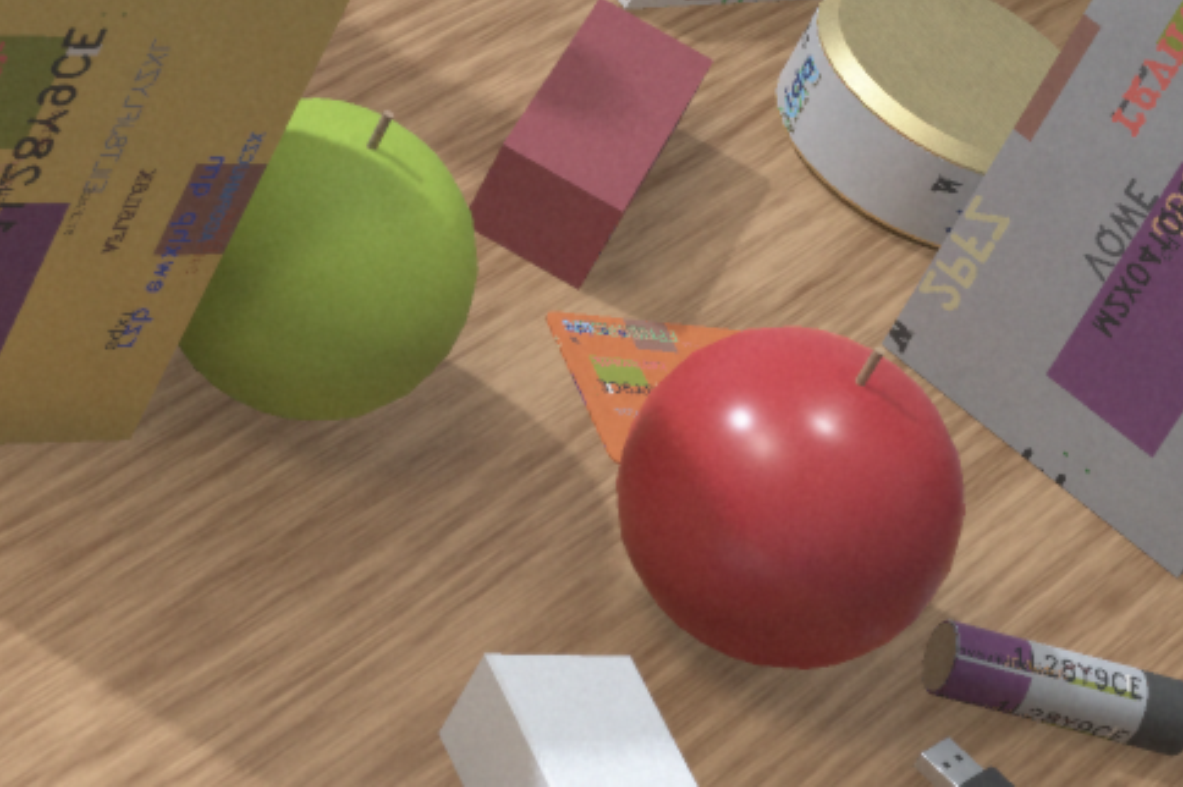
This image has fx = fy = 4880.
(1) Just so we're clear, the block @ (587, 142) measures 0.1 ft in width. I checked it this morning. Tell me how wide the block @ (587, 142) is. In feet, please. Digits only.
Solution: 0.1
